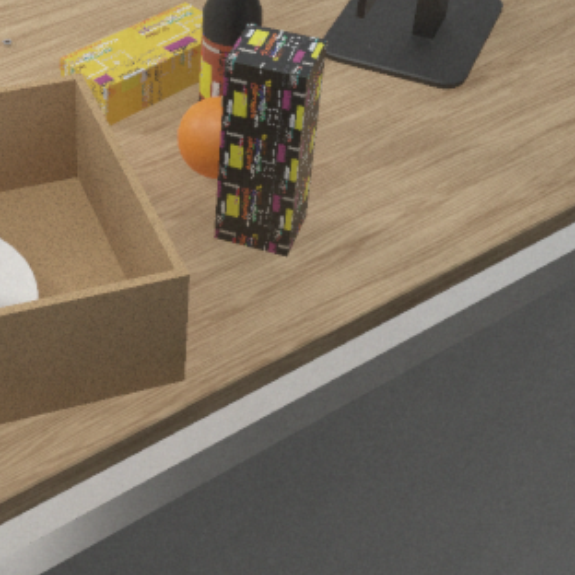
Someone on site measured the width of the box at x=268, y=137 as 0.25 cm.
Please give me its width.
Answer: It looks closer to 8.2 cm, so I'd double-check that 0.25 cm.
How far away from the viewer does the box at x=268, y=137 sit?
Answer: 113.5 cm
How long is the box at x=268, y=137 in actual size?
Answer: 21 cm
